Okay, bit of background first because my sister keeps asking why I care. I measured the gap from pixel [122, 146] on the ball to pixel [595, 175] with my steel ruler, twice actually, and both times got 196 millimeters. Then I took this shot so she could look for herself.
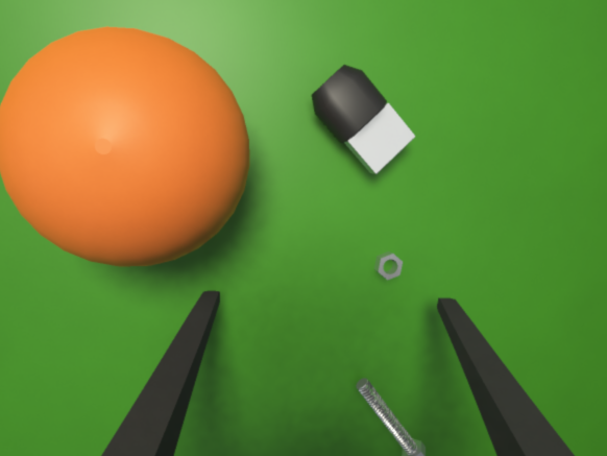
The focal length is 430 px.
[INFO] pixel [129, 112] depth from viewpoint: 93 millimeters
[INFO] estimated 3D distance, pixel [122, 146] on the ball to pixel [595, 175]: 196 millimeters
